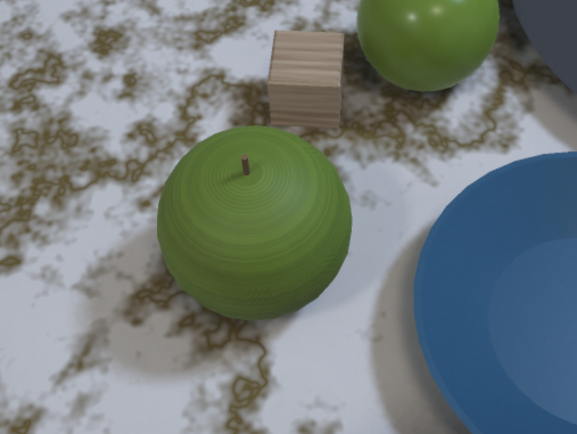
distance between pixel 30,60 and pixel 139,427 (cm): 22
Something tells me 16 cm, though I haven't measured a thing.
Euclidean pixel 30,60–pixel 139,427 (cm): 22
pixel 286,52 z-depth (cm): 37
